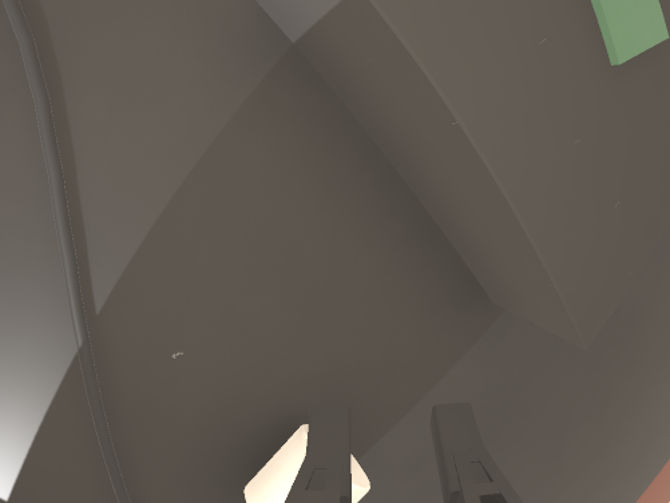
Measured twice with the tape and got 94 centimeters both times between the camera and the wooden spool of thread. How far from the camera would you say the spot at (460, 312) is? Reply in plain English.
It's 18.8 centimeters away.
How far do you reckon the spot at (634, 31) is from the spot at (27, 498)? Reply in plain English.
~29.9 centimeters
